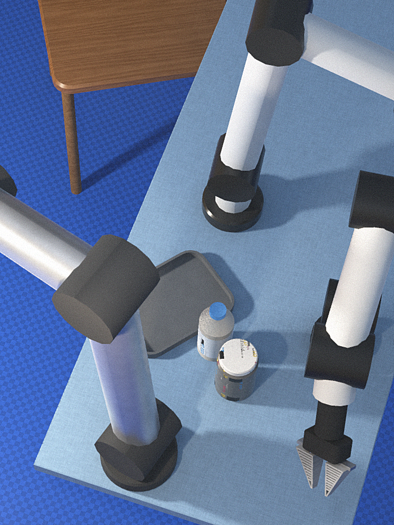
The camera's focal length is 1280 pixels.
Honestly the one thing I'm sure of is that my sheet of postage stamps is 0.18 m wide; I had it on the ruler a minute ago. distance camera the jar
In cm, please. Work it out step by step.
True size ≈ 7.2 cm
Edges: (216, 367), (256, 372)
Apparent size = √((256 − 216)² + (372 − 367)²) = 40 px
Distance from the camera = focal length × true size ÷ apparent size = 1280 × 7.2 ÷ 40 = 230.4 cm
